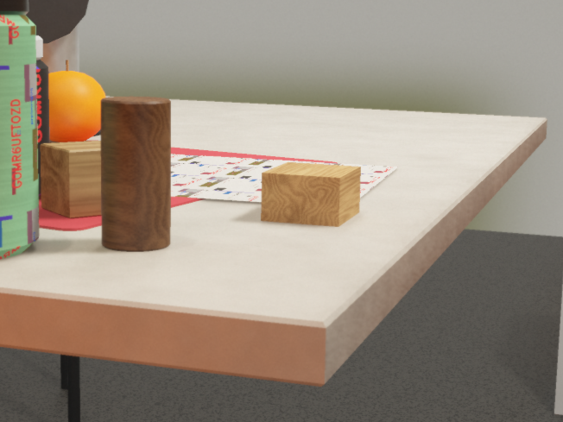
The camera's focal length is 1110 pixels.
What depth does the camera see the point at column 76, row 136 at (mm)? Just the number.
1020
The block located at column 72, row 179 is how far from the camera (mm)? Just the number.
664
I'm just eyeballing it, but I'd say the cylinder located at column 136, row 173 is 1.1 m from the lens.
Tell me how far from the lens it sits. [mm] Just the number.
581
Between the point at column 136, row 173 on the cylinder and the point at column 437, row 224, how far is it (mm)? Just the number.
213
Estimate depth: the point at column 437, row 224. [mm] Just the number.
700
